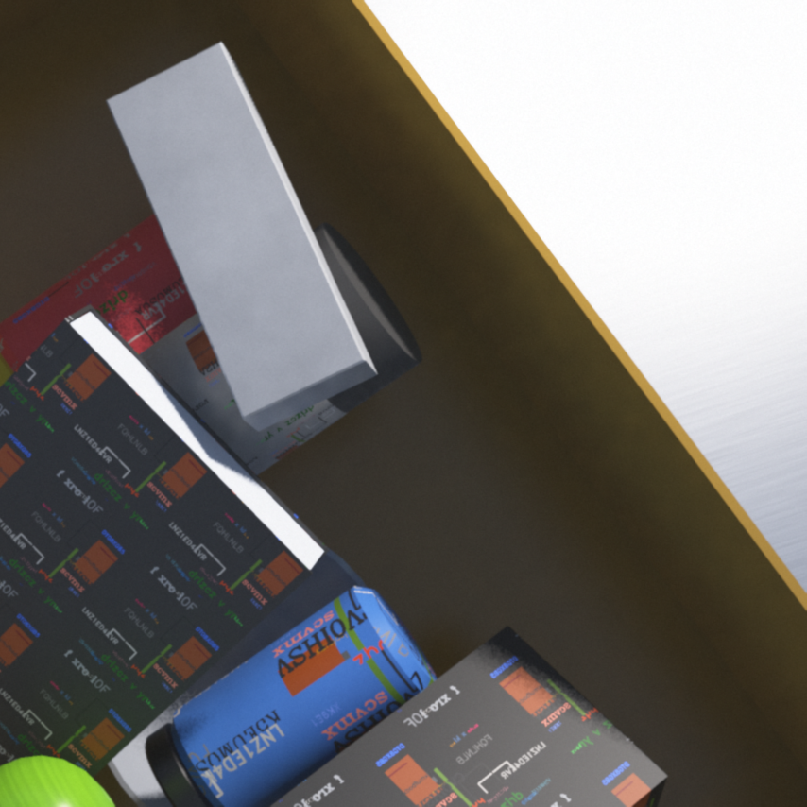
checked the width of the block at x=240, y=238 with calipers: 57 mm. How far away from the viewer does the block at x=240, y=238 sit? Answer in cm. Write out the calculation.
Actual size ≈ 5.7 cm (as stated)
Edges: (177, 265), (302, 208)
Size in the image = sqrt((302 - 177)^2 + (265 - 208)^2) = 137 px
Focal length ≈ 2080 px
Distance from the camera = focal length * actual size / size in the image = 2080 * 5.7 / 137 = 86.5 cm
